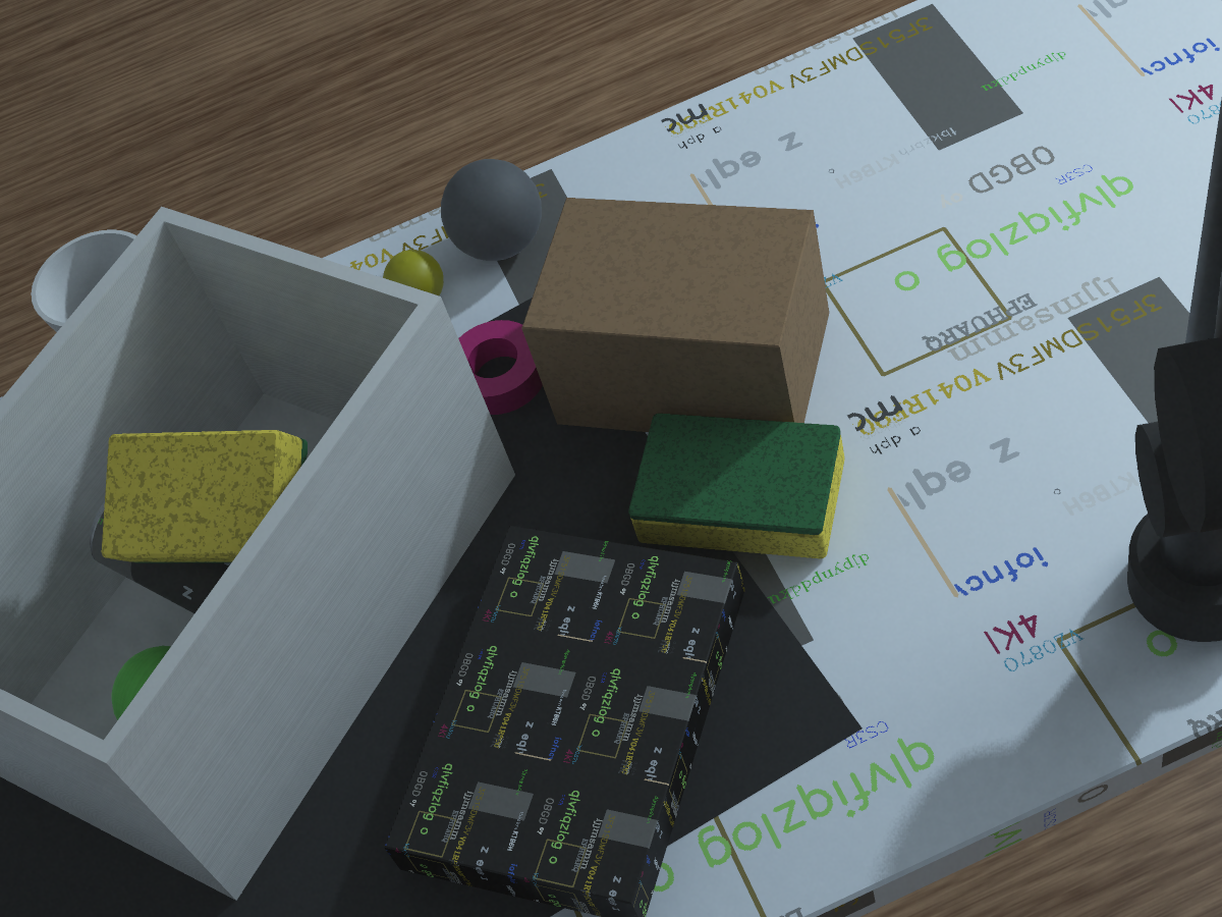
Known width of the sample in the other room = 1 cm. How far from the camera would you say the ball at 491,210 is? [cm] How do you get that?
Actual span ≈ 6.5 cm
Opposite edges: (441, 209), (541, 209)
Span in pixels = 541 - 441 = 100 px
Focal length ≈ 1830 px
Distance from the camera = focal length * actual span / span in pixels = 1830 * 6.5 / 100 = 119.0 cm
